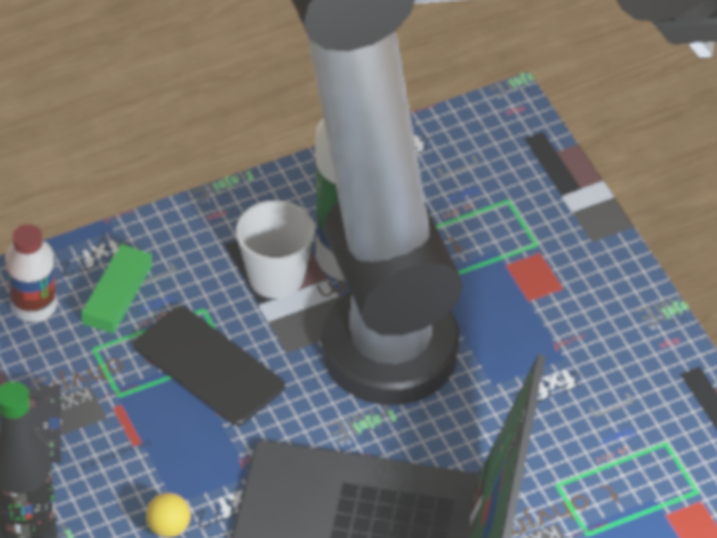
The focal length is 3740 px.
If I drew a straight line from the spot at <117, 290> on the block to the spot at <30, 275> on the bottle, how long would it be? That's roughly 0.11 m.
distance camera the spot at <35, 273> It's 3.77 m away.
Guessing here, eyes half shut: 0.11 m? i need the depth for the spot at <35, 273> It's about 3.77 m away.
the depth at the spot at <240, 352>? I'd estimate 3.79 m.
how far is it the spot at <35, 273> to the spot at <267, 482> It's about 0.32 m.
